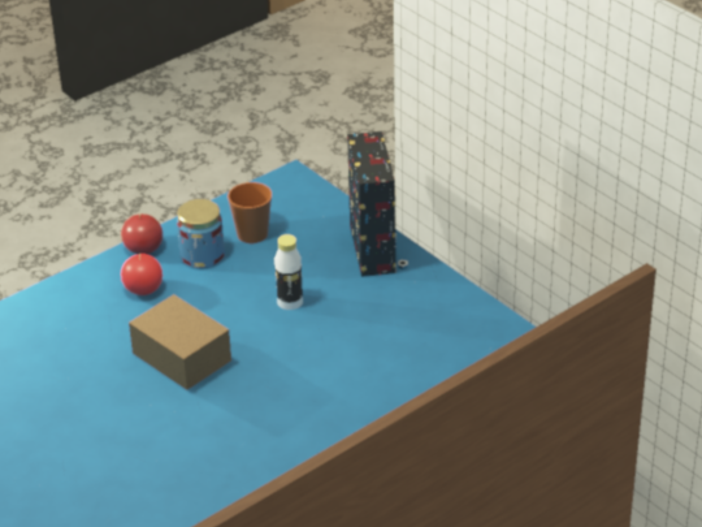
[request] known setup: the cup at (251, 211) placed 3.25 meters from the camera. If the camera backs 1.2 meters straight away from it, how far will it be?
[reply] 4.45 meters
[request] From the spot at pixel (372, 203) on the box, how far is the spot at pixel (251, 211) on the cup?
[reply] 0.24 meters
